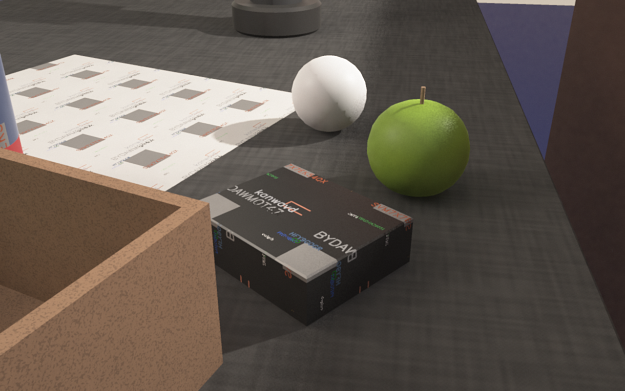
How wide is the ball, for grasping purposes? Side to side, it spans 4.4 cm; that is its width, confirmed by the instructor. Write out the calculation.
Physical span ≈ 4.4 cm (your figure)
There's nothing to calculate: the width is 4.4 cm.
